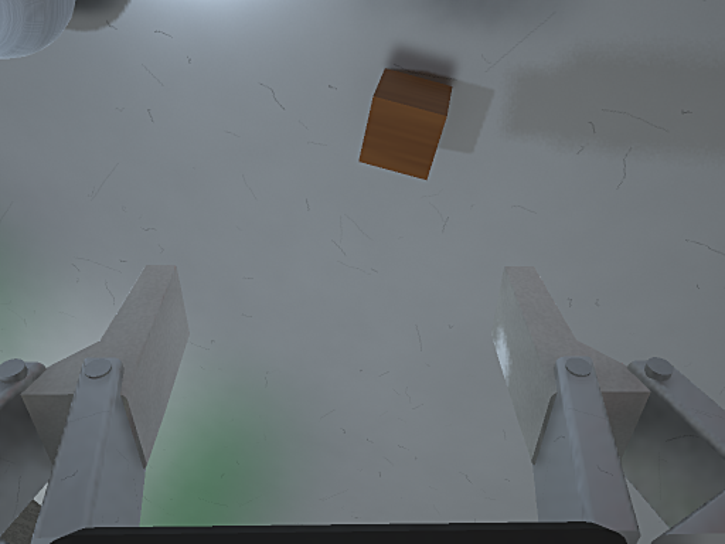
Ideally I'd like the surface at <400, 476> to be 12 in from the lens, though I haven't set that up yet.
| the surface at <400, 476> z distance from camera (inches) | 16.4 |
